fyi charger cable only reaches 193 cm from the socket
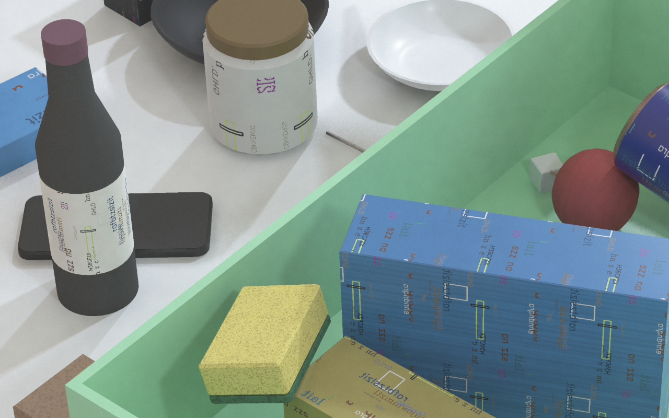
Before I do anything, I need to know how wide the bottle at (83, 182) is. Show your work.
Depth ≈ 158.0 cm
Opposite edges: (38, 172), (124, 162)
Apparent span = √((124 − 38)² + (172 − 162)²) = 87 px
Focal length ≈ 2270 px
True span = depth × apparent span / focal length = 158.0 × 87 / 2270 = 6.1 cm
